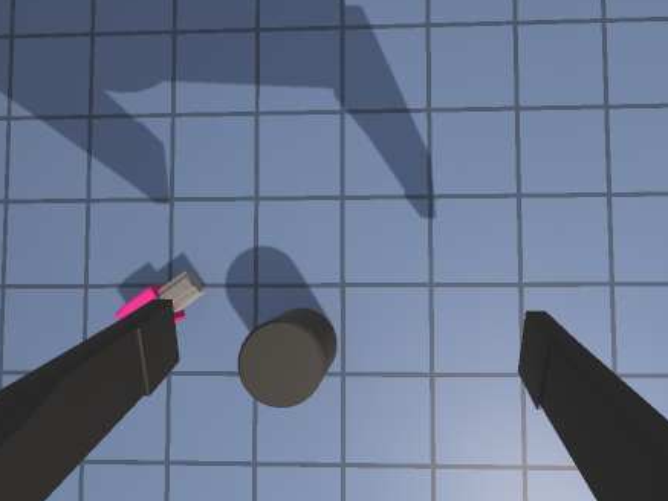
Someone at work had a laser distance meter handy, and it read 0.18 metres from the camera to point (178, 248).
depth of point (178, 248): 0.18 metres.
